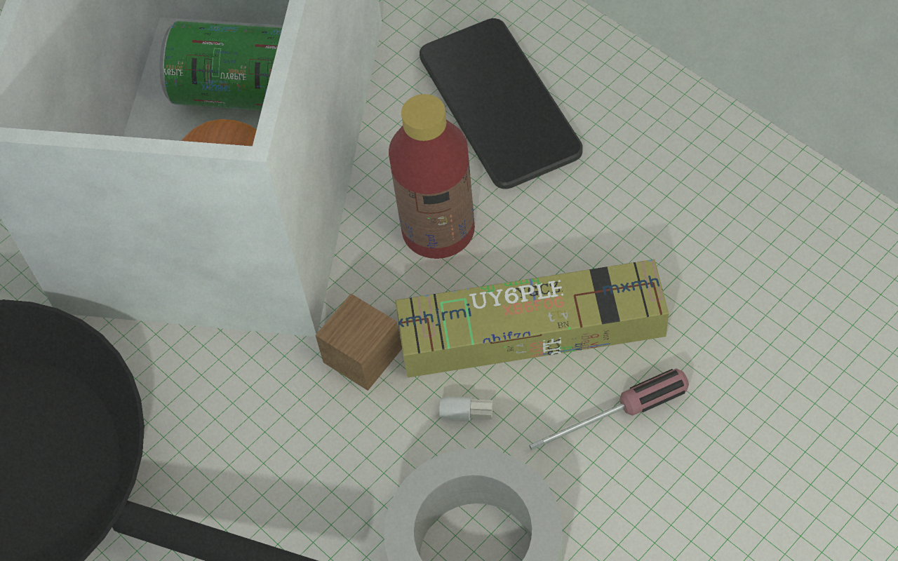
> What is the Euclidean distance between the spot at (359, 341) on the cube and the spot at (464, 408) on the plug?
0.087 meters.
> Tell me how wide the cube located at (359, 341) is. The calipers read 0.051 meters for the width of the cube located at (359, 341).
0.051 meters.
